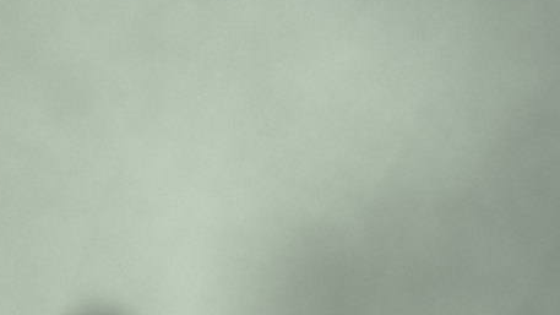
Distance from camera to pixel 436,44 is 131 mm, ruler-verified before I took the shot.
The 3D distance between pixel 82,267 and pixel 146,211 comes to 21 mm.
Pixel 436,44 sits 131 mm from the camera.
